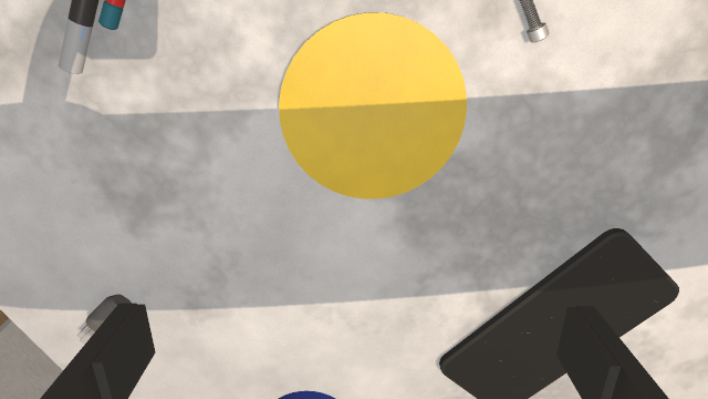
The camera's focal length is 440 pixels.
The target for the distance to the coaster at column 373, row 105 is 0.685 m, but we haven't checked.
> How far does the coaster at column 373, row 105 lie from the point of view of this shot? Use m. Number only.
0.234
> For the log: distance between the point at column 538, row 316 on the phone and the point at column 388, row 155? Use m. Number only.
0.151
